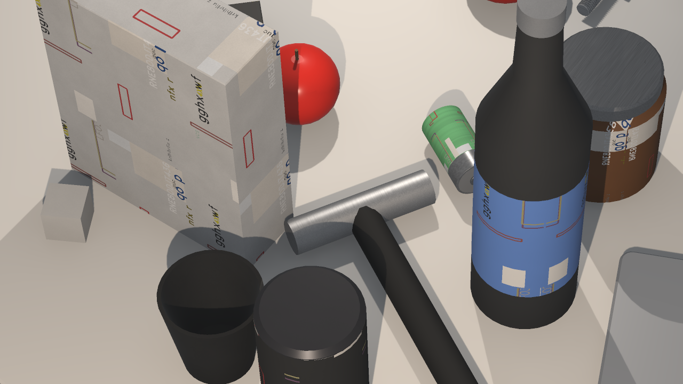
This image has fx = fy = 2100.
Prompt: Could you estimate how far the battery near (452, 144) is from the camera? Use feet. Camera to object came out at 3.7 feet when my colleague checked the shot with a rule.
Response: 3.7 feet

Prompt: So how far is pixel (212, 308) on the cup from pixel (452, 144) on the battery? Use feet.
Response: 0.5 feet

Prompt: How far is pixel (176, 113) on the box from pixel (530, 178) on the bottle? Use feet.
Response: 0.6 feet

